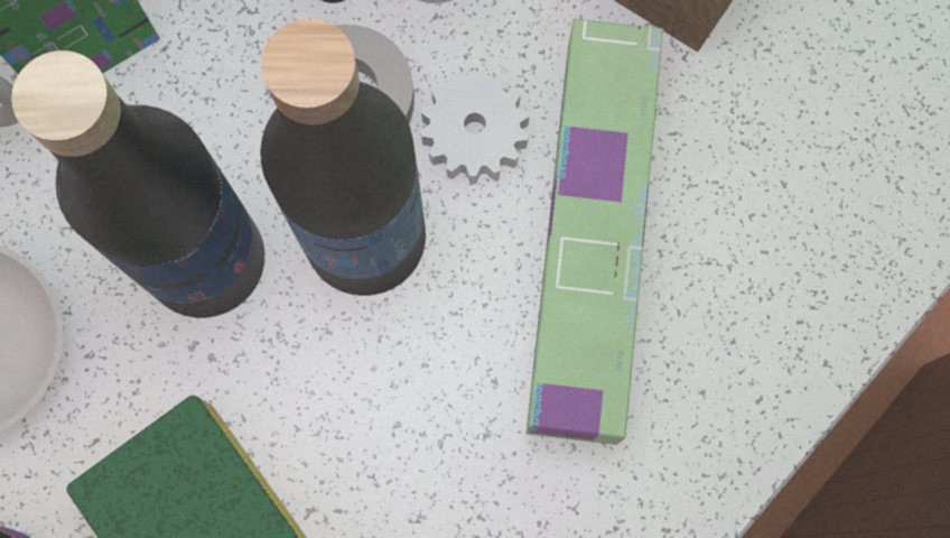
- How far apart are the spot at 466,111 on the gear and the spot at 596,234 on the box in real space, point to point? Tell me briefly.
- Close to 94 mm.
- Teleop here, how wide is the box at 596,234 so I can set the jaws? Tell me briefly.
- It's about 44 mm across.
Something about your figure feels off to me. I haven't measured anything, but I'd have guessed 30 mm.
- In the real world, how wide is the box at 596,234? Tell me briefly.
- I'd estimate 44 mm.
